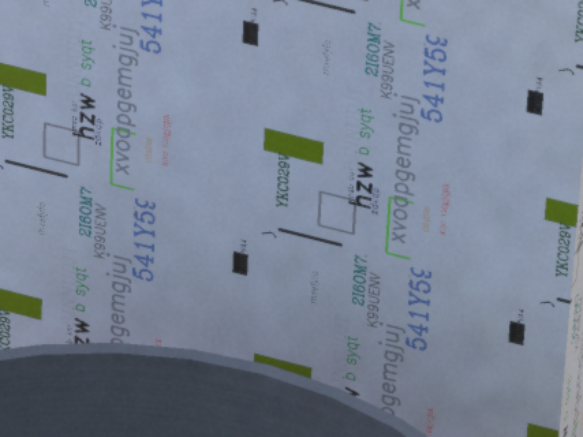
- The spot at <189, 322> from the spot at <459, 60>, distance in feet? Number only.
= 0.3
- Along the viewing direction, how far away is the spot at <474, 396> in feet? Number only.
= 4.2
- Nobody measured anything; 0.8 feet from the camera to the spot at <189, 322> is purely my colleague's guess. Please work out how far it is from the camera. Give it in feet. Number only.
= 4.3
